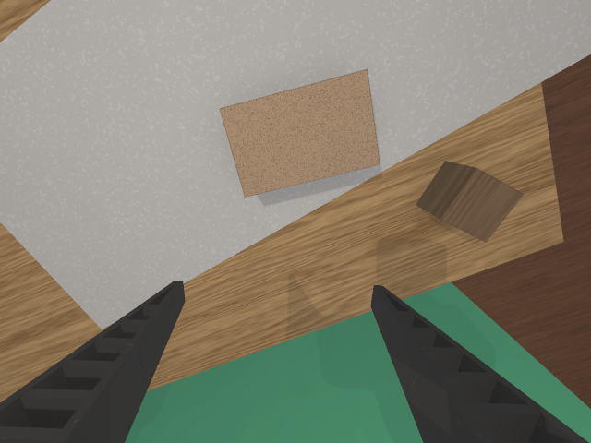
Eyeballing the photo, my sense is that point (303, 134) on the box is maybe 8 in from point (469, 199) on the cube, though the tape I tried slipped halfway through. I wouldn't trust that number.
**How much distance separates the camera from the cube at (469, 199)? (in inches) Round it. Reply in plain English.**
The depth of the cube at (469, 199) is 11 in.

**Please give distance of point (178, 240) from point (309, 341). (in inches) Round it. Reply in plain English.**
Measured point to point, point (178, 240) and point (309, 341) are 22 in apart.

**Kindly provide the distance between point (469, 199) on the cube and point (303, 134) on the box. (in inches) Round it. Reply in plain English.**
The distance from point (469, 199) on the cube to point (303, 134) on the box is 6 in.

